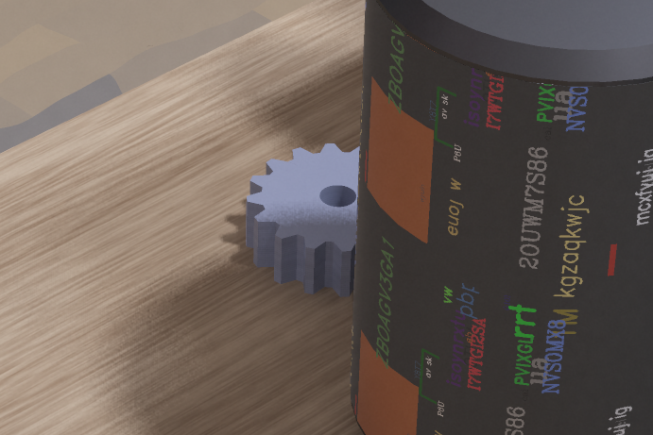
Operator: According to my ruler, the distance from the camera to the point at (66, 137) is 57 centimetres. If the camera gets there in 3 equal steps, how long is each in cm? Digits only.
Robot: 19
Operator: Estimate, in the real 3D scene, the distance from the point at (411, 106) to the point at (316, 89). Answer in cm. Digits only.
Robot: 14.3
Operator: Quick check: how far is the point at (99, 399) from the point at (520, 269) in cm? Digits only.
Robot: 9.3
